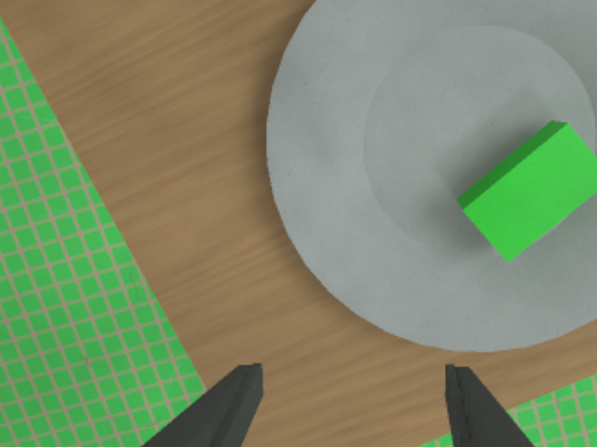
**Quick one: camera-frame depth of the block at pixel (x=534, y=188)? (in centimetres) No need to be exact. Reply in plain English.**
The distance from the camera to the block at pixel (x=534, y=188) is 18cm.

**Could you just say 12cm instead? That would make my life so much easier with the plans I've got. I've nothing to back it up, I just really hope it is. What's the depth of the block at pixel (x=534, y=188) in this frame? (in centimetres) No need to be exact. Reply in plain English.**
The camera sees the block at pixel (x=534, y=188) at a depth of 18cm.

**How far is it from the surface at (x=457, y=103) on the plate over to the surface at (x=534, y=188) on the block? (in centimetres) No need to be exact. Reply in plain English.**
Between the surface at (x=457, y=103) on the plate and the surface at (x=534, y=188) on the block, the distance is 4cm.

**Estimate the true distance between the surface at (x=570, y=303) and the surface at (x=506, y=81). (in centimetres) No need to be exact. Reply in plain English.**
Straight-line distance, the surface at (x=570, y=303) to the surface at (x=506, y=81): 9cm.

